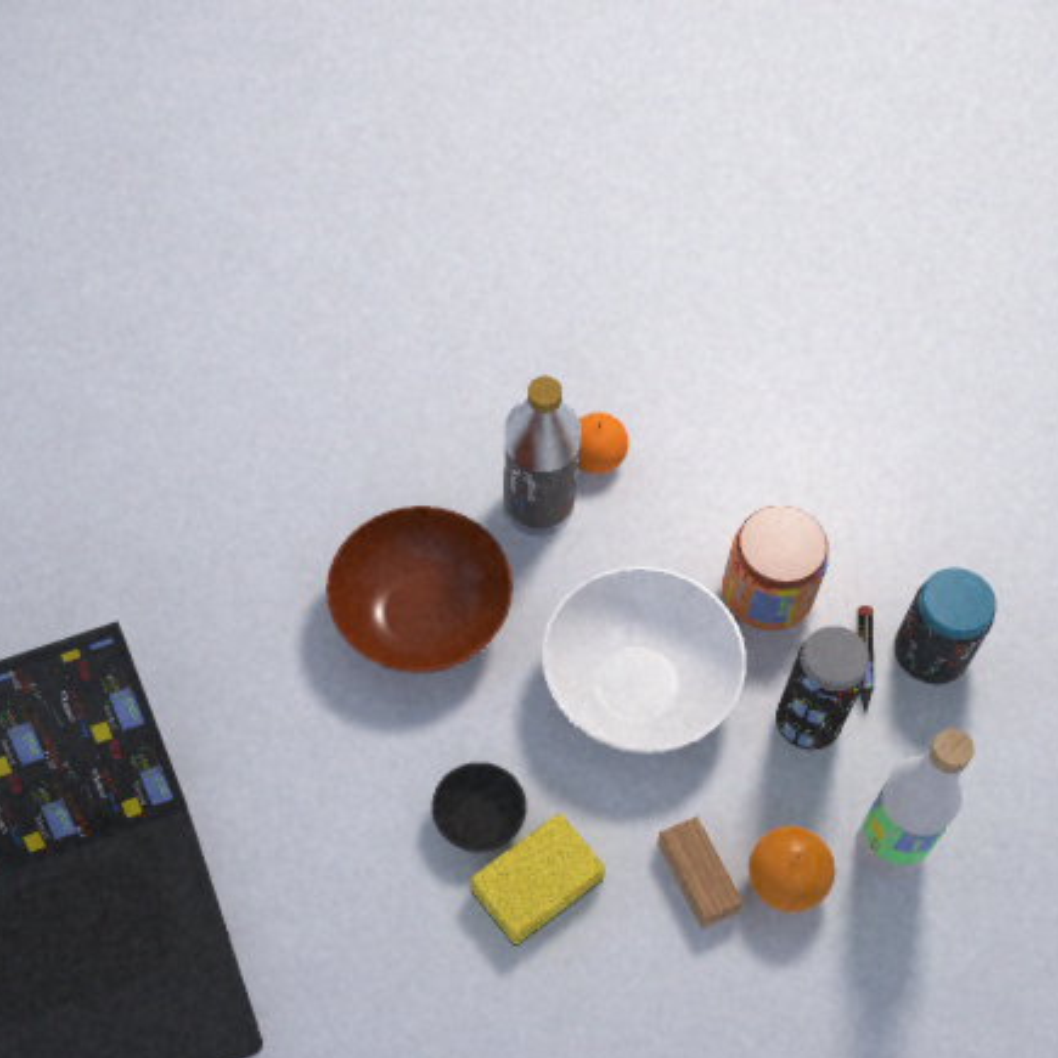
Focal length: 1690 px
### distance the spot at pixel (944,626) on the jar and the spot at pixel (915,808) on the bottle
about 20 centimetres

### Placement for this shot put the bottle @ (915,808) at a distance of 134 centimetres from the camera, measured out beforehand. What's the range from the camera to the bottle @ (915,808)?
134 centimetres

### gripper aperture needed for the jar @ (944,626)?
about 7 centimetres

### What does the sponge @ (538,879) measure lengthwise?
about 10 centimetres

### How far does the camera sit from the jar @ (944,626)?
about 146 centimetres

